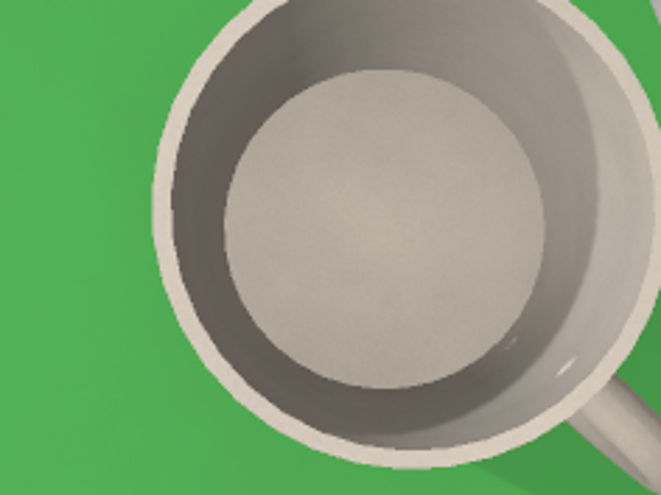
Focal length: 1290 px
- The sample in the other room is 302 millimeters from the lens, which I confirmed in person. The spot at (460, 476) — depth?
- I'd estimate 322 millimeters.
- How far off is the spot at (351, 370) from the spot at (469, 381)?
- That's roughly 38 millimeters.
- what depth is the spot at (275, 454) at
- 322 millimeters from the camera.
